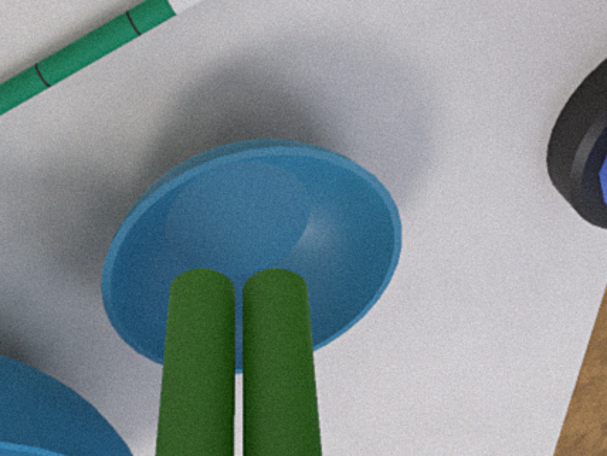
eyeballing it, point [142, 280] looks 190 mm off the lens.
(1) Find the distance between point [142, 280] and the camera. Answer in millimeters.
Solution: 267
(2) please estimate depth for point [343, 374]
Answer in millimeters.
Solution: 367
